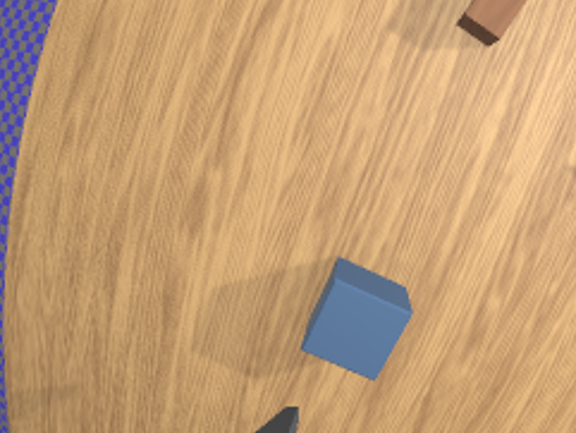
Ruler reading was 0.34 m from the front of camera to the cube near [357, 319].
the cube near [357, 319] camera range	0.34 m.
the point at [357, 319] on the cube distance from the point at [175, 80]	0.263 m.
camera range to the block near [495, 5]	0.31 m.
